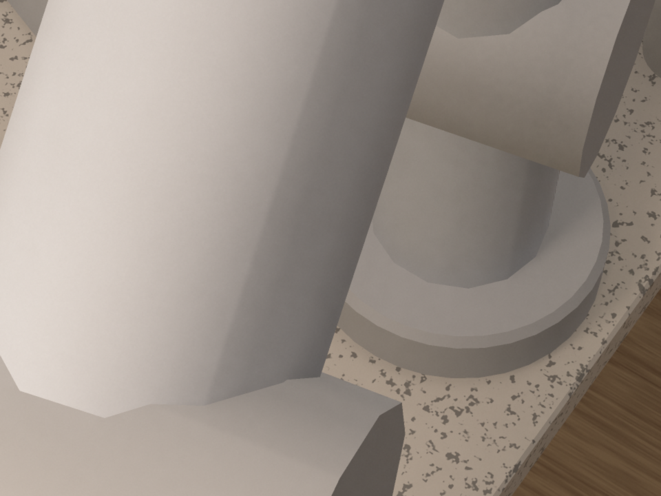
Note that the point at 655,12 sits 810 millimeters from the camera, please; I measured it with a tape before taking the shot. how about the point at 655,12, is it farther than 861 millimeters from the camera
Nope.
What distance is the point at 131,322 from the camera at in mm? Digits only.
324
